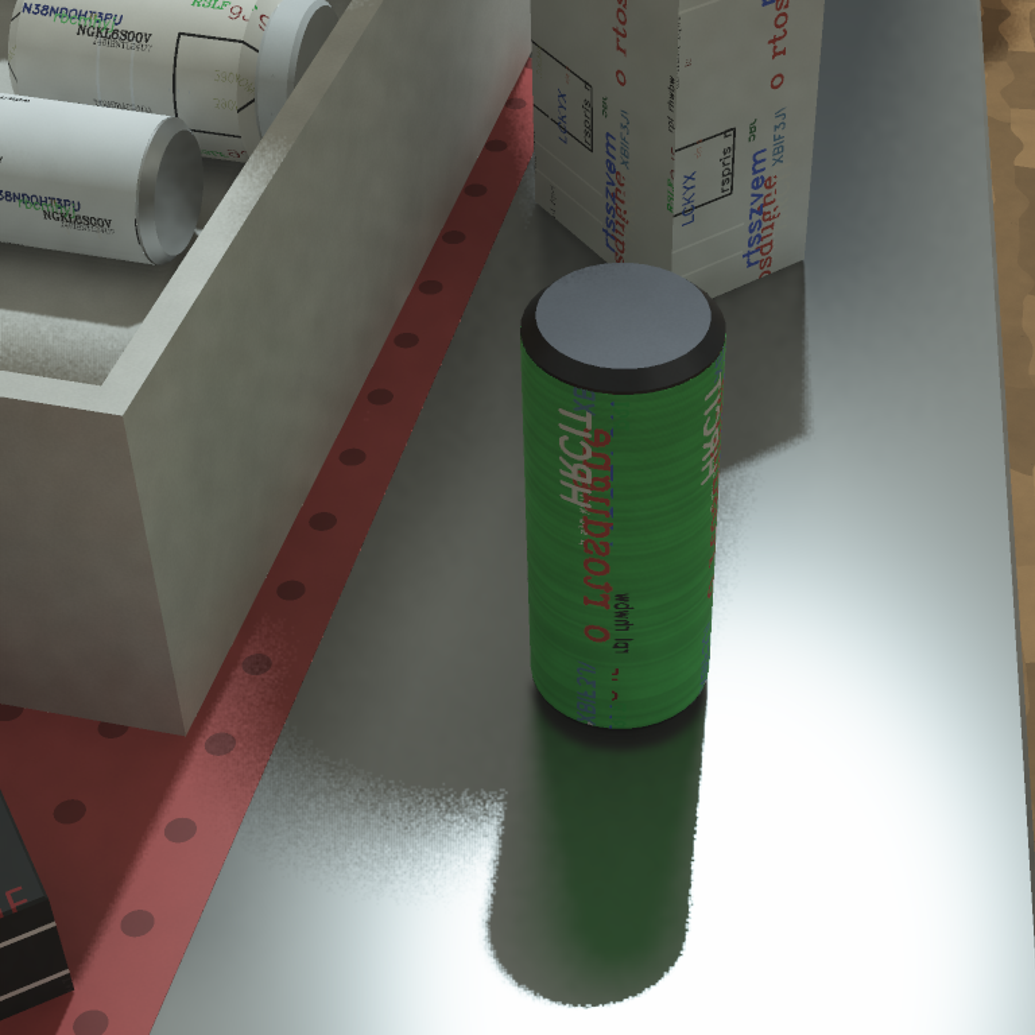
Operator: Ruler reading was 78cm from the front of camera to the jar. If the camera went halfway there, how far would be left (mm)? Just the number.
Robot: 390
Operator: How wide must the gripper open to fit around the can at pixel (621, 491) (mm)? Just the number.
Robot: 51
